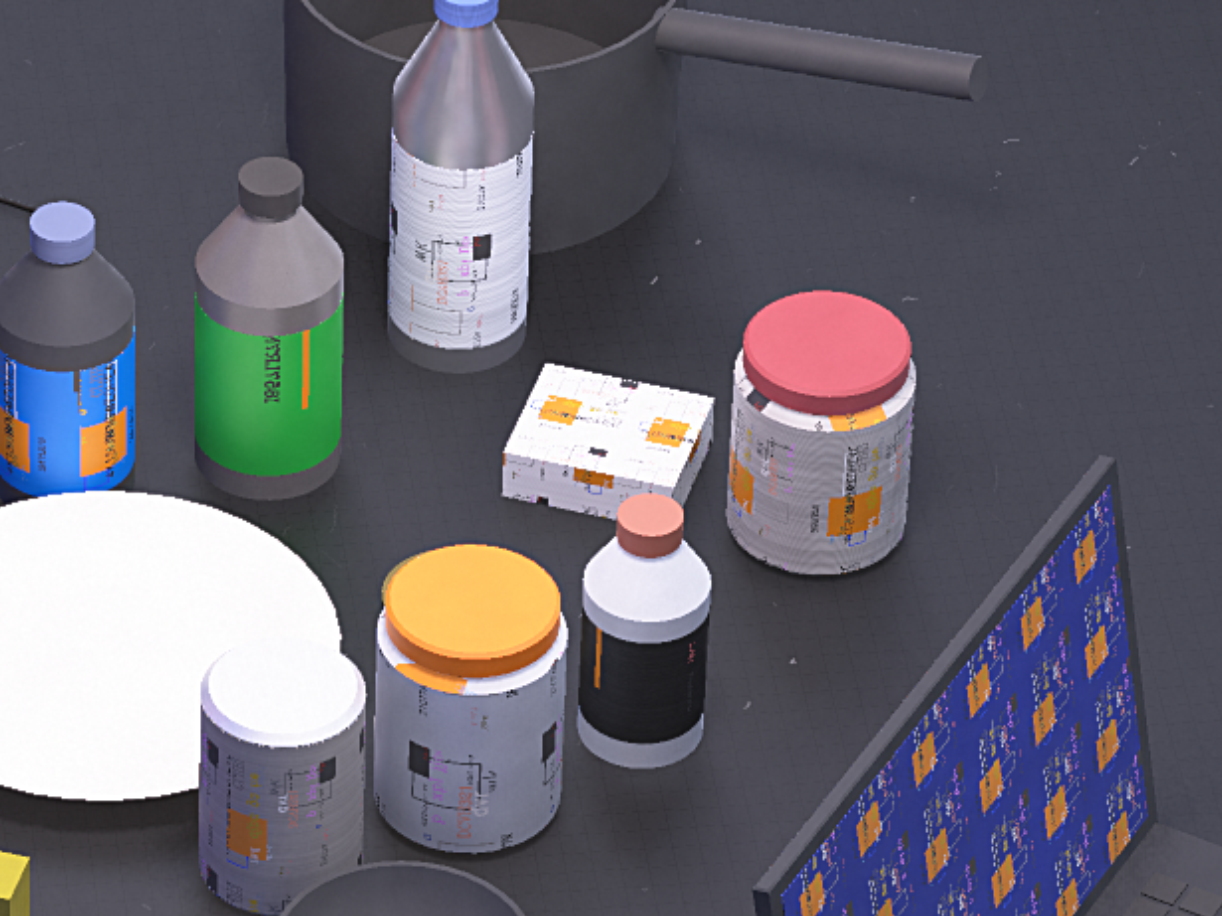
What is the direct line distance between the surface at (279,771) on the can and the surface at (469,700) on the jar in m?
About 0.09 metres

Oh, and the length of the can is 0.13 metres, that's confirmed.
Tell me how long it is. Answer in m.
0.13 metres

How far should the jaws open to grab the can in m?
About 0.08 metres

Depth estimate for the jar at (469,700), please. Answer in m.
About 4.2 metres

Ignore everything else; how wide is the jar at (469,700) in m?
About 0.09 metres

